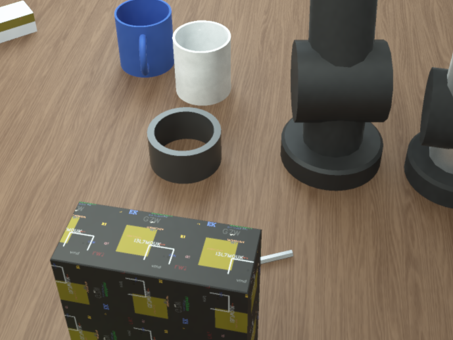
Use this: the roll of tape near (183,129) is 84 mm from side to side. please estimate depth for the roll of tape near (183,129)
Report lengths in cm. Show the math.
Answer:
Real size ≈ 8.4 cm (as stated)
Edge pixels: (148, 145), (221, 145)
Size in the image = 221 − 148 = 73 px
Focal length ≈ 690 px
Distance = focal length × real size ÷ size in the image = 690 × 8.4 ÷ 73 = 79.4 cm
